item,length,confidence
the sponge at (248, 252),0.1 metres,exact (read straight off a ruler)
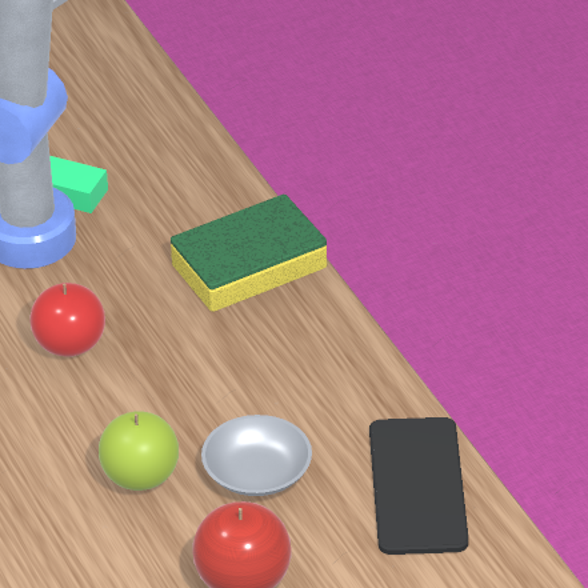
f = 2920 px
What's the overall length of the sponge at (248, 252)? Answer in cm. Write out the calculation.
Actual span ≈ 10.0 cm (given)
No estimate is needed, so the answer is 10.0 cm.
